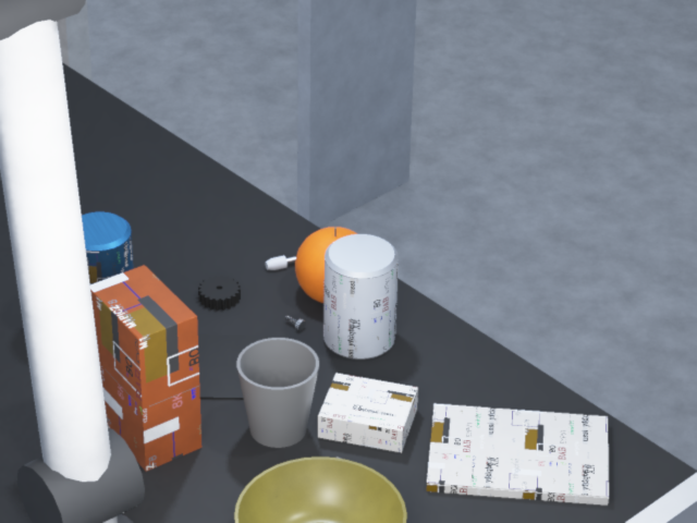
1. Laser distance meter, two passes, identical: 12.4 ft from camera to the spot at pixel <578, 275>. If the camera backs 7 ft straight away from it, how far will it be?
19.4 ft
